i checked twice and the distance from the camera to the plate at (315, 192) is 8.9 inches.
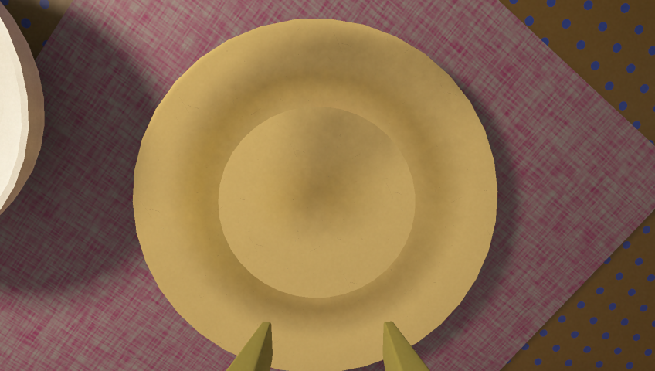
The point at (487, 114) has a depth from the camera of 8.8 inches.
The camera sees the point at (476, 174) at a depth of 8.5 inches.
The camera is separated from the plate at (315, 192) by 8.9 inches.
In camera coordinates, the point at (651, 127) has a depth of 9.1 inches.
